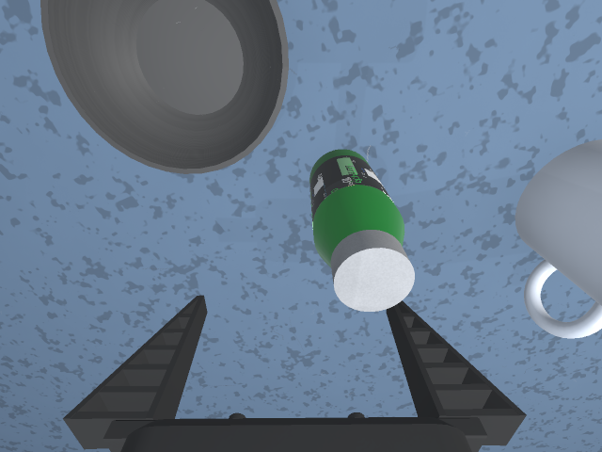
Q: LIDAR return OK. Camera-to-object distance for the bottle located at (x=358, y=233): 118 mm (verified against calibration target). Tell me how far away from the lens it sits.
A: That's 118 mm.
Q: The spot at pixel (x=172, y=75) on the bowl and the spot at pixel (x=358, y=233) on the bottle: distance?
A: 143 mm
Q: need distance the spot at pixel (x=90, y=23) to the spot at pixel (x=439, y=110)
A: It comes to 196 mm.
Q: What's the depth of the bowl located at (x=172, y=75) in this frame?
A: 176 mm from the camera.
